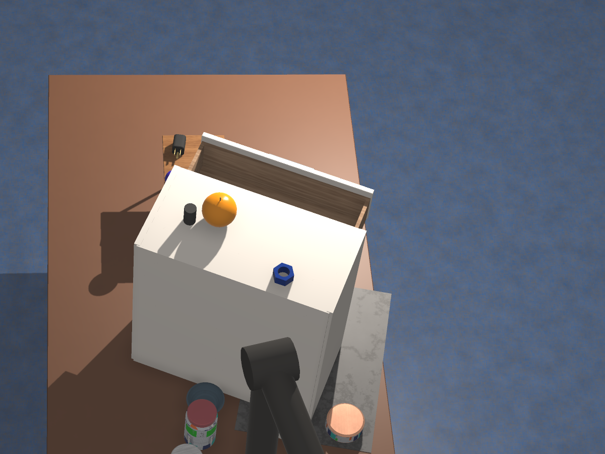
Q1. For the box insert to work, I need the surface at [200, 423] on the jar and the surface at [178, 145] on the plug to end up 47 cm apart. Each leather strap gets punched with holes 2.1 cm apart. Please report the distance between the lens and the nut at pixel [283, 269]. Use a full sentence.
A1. The camera sees the nut at pixel [283, 269] at a depth of 333 cm.

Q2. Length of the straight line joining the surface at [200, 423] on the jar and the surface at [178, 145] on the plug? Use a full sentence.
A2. A string stretched from the surface at [200, 423] on the jar to the surface at [178, 145] on the plug would measure 68 cm.

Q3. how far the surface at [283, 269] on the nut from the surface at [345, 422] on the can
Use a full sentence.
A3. Going straight from the surface at [283, 269] on the nut to the surface at [345, 422] on the can covers 48 cm.

